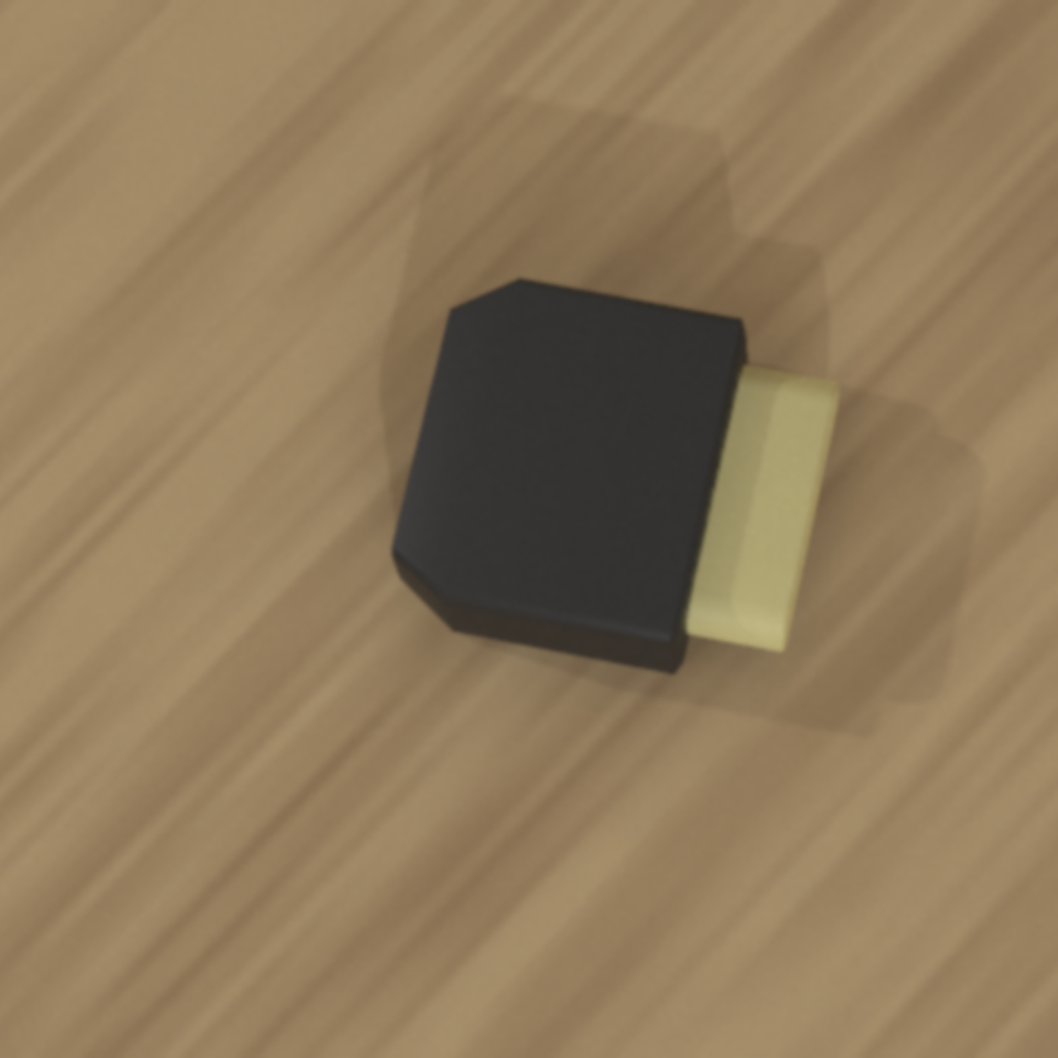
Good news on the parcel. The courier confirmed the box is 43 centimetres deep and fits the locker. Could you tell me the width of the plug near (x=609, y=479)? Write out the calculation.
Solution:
Depth ~ 38.1 cm
Edges: (417, 439), (812, 518)
Span in the image = sqrt((812 - 417)**2 + (518 - 439)**2) = 403 px
Focal length ~ 4030 px
Physical span = depth * span in the image / focal length = 38.1 * 403 / 4030 = 3.8 cm
